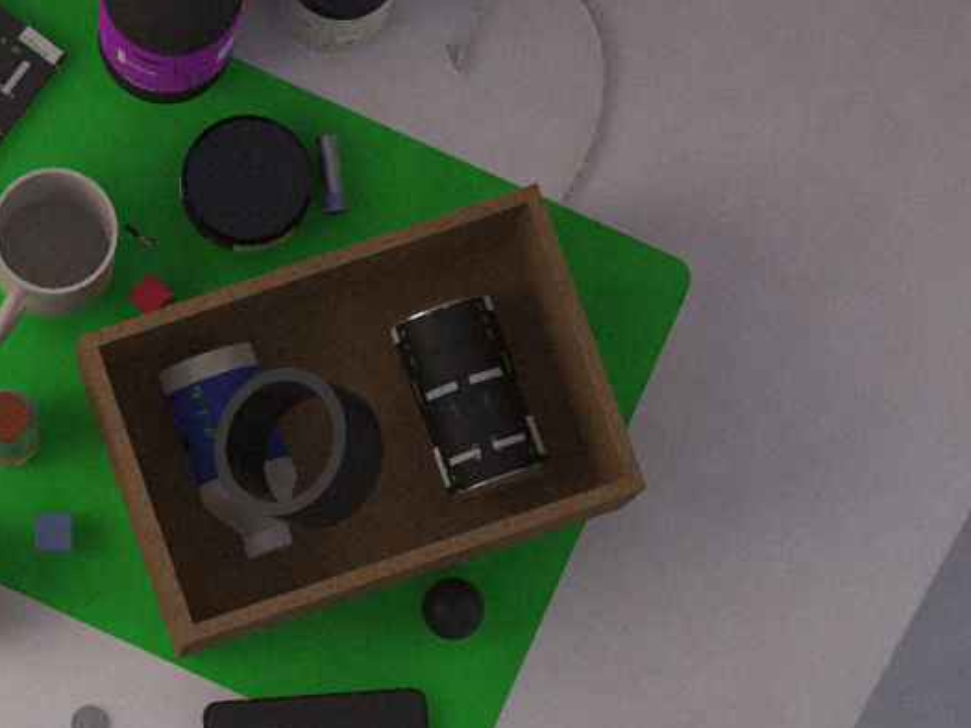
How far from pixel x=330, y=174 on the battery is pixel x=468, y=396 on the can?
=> 0.6ft.
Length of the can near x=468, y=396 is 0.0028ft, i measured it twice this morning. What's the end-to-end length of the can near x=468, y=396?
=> About 0.4ft, going by the photo. Is 0.0028ft a typo?
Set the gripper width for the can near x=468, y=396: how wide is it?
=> 0.2ft.
